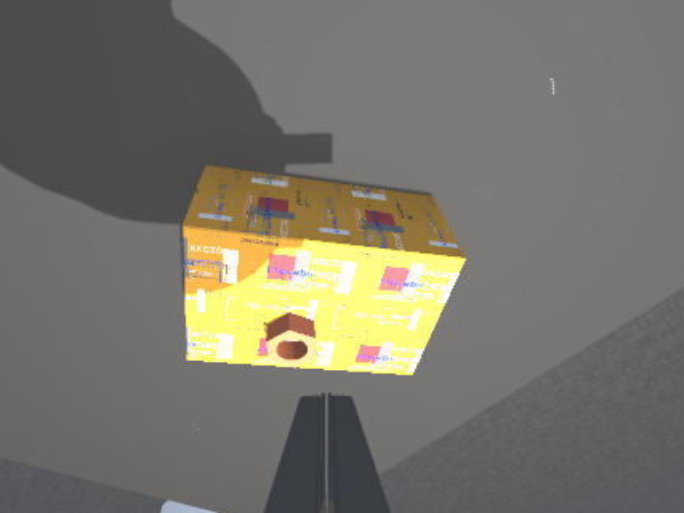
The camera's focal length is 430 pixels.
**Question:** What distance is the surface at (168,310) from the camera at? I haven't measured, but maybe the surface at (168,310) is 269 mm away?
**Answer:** 306 mm

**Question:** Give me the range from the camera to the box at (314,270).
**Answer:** 212 mm

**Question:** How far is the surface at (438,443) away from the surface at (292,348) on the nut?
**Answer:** 1956 mm

